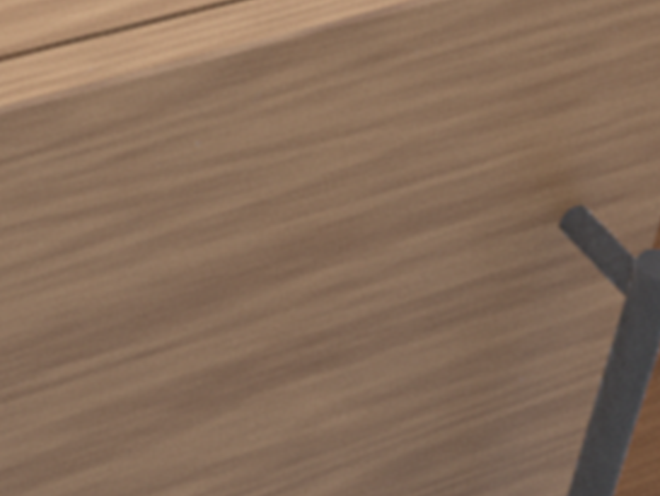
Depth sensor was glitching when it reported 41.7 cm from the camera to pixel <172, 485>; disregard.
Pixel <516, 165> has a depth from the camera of 58.6 cm.
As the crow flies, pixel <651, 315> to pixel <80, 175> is 14.7 cm.
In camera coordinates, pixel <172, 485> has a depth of 59 cm.
